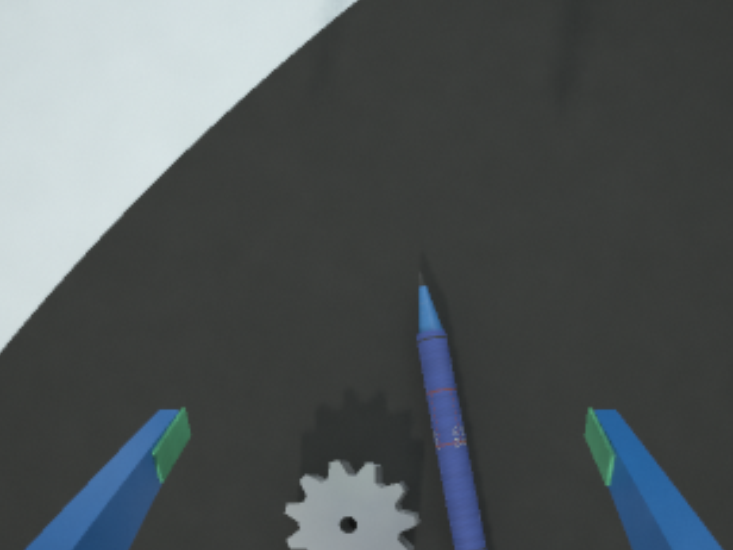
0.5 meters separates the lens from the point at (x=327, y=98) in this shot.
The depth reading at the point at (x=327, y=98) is 0.5 meters.
